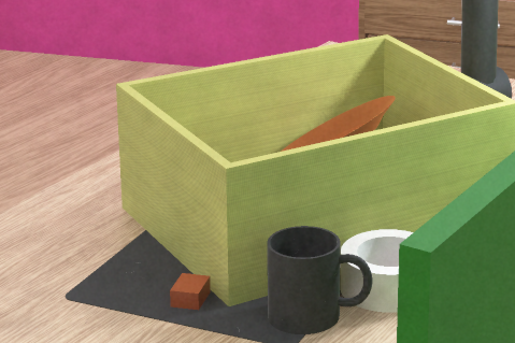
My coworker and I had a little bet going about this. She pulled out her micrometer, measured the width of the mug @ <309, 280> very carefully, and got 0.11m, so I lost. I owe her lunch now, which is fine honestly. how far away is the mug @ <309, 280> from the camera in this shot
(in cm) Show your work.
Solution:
True size = 11.0 cm (given)
Edges: (268, 280), (371, 279)
Size in the image = sqrt((371 - 268)^2 + (280 - 279)^2) = 103 px
Focal length ≈ 1440 px
Depth = focal length * true size / size in the image = 1440 * 11.0 / 103 = 153.8 cm
